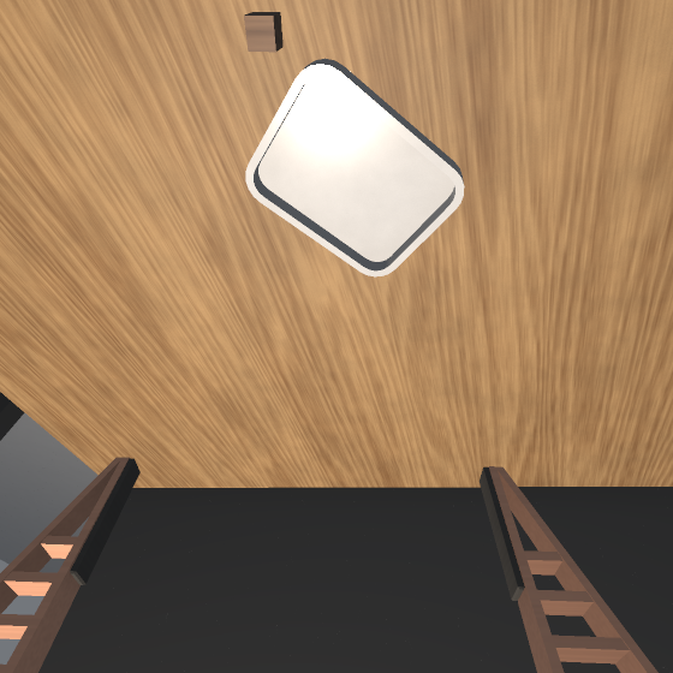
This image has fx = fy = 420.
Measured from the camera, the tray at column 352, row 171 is 13 in away.
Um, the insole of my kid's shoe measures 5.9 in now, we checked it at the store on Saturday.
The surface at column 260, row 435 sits 24 in from the camera.
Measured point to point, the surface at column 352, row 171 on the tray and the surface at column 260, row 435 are 16 in apart.
